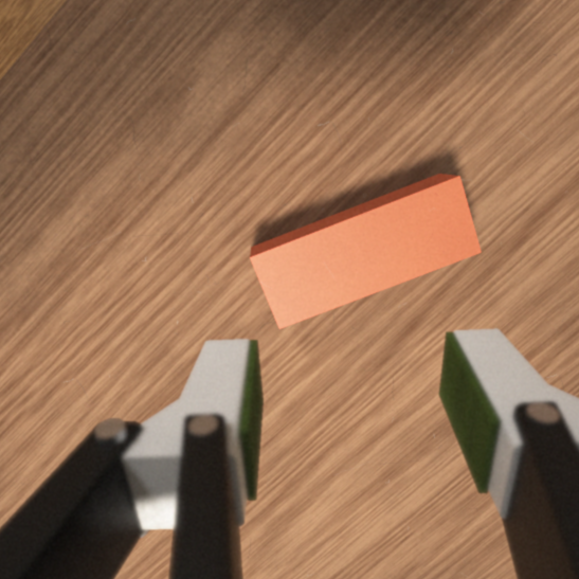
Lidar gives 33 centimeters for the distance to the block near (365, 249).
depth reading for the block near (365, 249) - 33 centimeters
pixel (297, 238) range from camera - 32.7 centimeters
